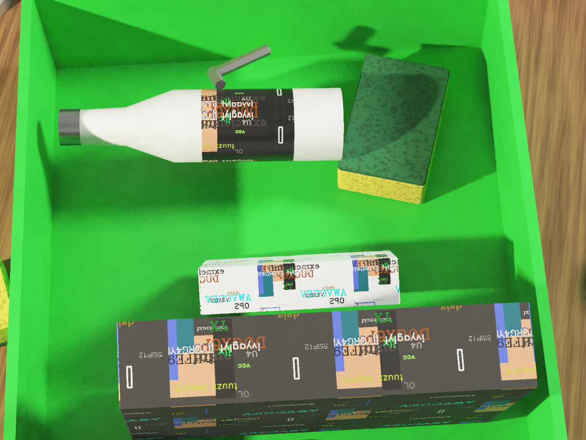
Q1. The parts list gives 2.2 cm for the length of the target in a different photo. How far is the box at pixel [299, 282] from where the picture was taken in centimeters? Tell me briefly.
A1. About 114.1 cm.

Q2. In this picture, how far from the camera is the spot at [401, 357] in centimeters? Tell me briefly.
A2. 100.3 cm or so.

